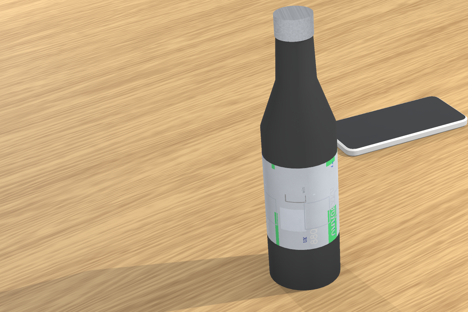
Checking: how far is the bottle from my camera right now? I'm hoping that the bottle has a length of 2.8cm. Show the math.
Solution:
Physical size ~ 23.5 cm
Opposite edges: (291, 5), (308, 289)
Apparent size = sqrt((308 - 291)**2 + (289 - 5)**2) = 285 px
Focal length ~ 1060 px
Distance = focal length * physical size / apparent size = 1060 * 23.5 / 285 = 87.4 cm
